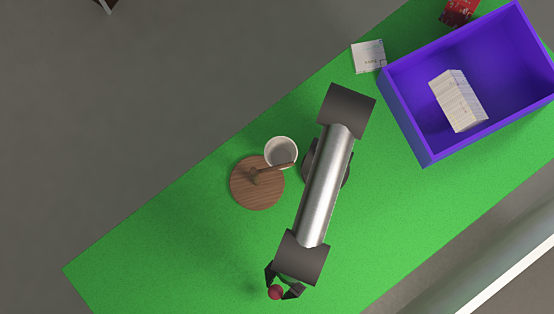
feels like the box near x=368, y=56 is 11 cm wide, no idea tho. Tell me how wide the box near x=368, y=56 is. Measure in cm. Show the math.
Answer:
Depth ≈ 239.9 cm
Edge pixels: (353, 59), (384, 53)
Size in pixels = √((384 − 353)² + (59 − 53)²) = 32 px
Focal length ≈ 910 px
Physical size = depth × size in pixels / focal length = 239.9 × 32 / 910 = 8.4 cm
